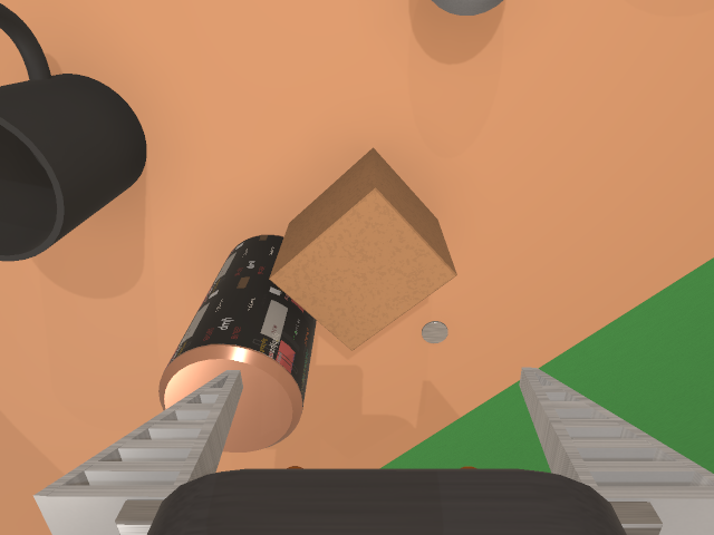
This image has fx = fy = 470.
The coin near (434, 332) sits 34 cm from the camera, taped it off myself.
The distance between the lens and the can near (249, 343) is 20.6 cm.
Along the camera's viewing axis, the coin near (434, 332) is 34 cm out.
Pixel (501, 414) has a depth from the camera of 127.3 cm.
